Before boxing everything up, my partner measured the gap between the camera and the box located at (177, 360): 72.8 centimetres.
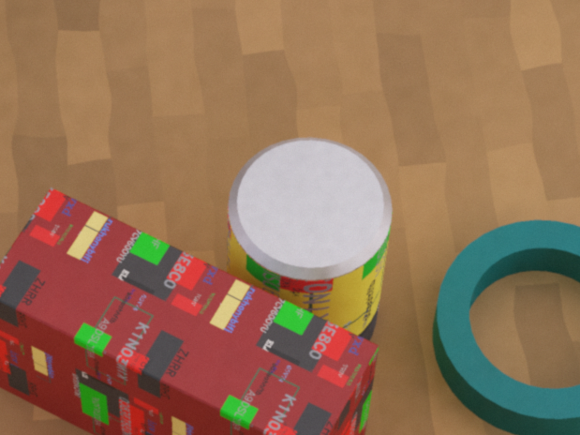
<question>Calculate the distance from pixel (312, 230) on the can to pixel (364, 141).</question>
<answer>12.2 centimetres</answer>
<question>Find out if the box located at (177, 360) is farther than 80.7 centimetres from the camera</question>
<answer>No</answer>
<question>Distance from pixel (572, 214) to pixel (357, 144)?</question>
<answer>8.7 centimetres</answer>
